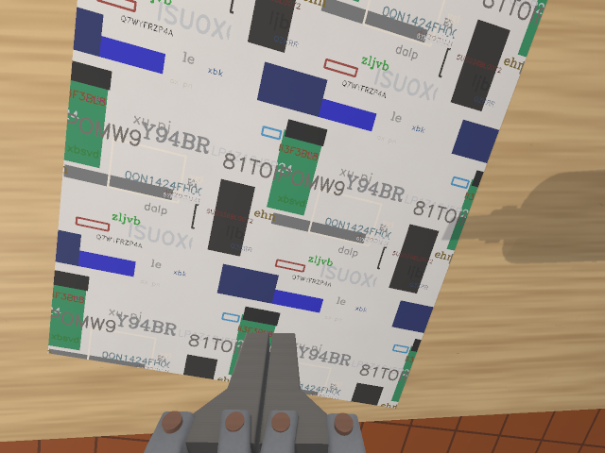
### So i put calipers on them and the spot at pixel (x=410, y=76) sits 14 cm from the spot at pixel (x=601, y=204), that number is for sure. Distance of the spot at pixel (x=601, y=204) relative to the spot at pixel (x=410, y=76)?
14 cm

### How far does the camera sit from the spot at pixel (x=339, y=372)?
20 cm

